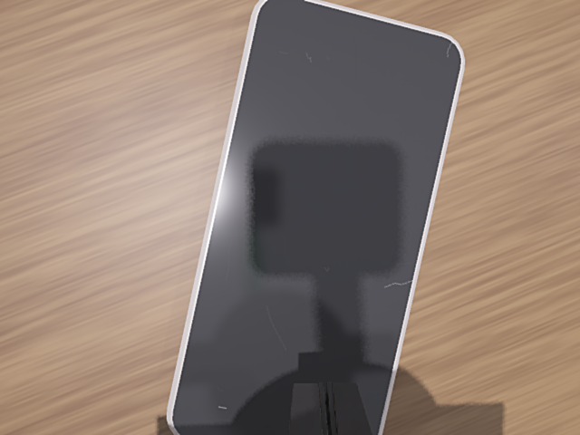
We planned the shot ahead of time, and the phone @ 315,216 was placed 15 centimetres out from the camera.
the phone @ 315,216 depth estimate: 15 centimetres
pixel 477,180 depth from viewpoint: 16.3 centimetres
